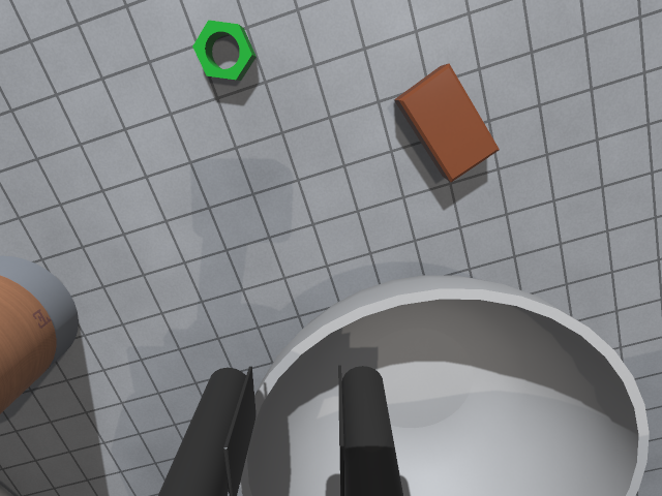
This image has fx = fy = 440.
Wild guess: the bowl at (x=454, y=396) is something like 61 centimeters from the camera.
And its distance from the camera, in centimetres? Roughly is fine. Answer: 18
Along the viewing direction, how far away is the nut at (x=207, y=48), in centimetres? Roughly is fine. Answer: 14
